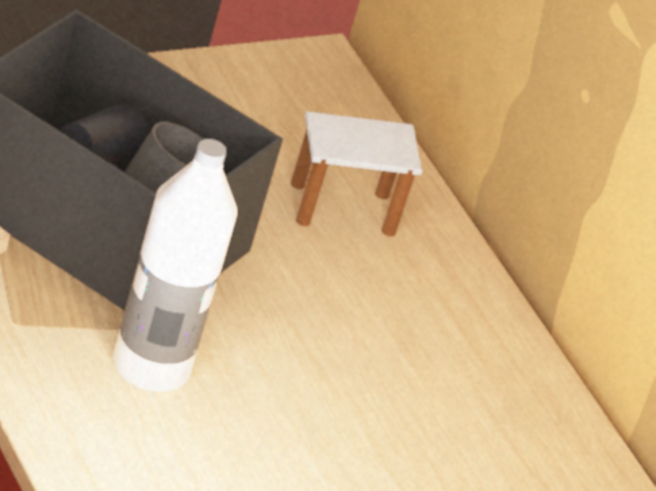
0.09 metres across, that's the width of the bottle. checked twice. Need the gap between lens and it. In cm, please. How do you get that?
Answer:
Physical span = 9.0 cm (your figure)
Endpoints: (141, 254), (218, 275)
Span in pixels = √((218 - 141)² + (275 - 254)²) = 80 px
Focal length ≈ 3670 px
Distance from the camera = focal length · physical span / span in pixels = 3670 · 9.0 / 80 = 412.9 cm
